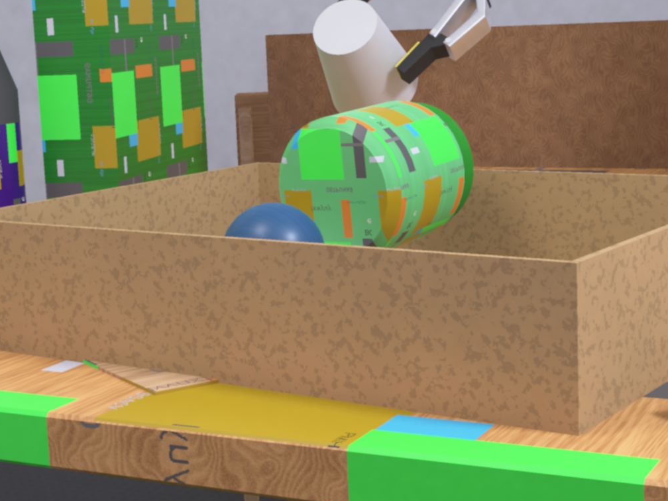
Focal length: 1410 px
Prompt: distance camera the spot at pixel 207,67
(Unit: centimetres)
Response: 414.8

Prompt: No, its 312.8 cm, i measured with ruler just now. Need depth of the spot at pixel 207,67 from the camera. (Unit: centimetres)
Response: 312.8

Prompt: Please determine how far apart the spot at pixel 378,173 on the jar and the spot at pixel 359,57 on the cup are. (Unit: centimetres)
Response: 20

